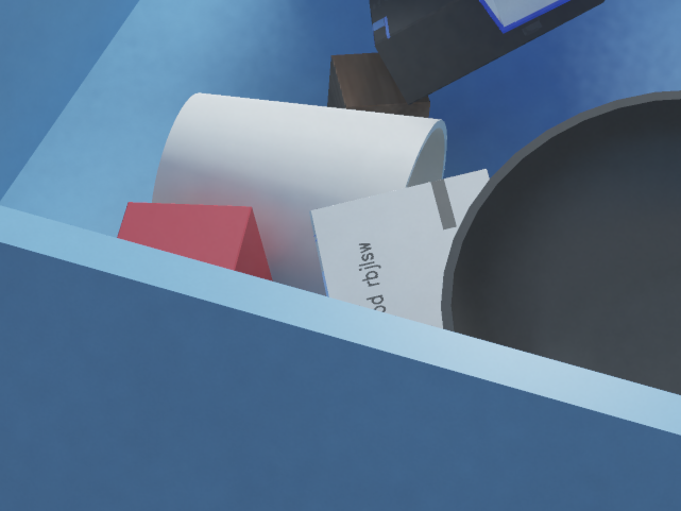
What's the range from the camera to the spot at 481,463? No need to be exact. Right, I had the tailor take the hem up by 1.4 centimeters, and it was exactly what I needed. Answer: Roughly 55 centimeters from the viewpoint.
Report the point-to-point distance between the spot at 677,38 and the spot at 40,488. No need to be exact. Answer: roughly 48 centimeters
